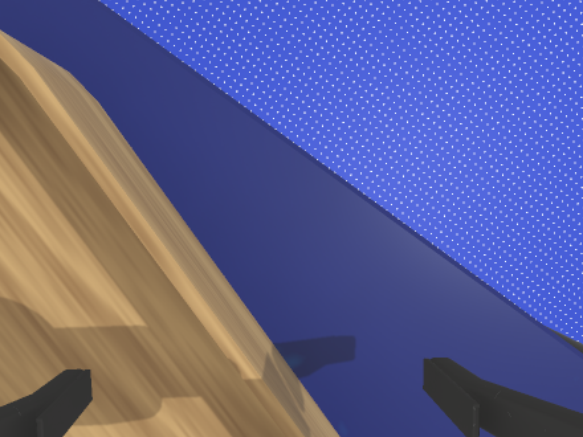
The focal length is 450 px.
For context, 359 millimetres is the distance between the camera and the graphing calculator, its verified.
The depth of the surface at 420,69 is 1073 millimetres.
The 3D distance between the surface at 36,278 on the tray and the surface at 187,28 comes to 993 millimetres.
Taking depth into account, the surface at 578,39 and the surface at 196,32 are 867 millimetres apart.
